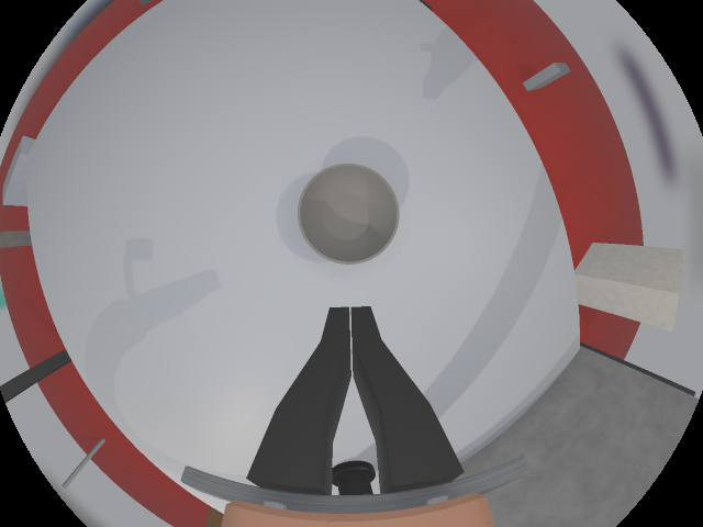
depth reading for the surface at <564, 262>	35.2 centimetres
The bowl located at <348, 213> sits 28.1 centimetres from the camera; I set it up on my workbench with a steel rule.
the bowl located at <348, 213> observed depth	28.1 centimetres
